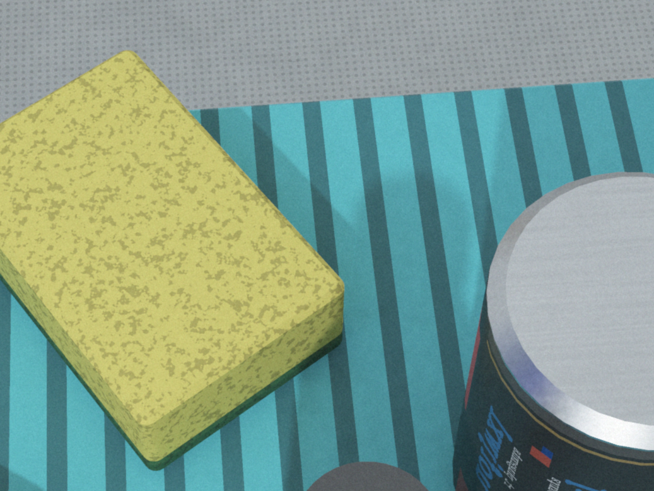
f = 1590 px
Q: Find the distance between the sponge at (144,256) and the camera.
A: About 460 mm.
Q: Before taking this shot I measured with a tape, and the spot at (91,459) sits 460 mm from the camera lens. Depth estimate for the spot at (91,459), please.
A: 460 mm.
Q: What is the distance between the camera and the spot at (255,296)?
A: About 448 mm.
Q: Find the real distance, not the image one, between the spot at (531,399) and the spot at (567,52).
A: About 1310 mm.
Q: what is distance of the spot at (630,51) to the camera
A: About 1632 mm.
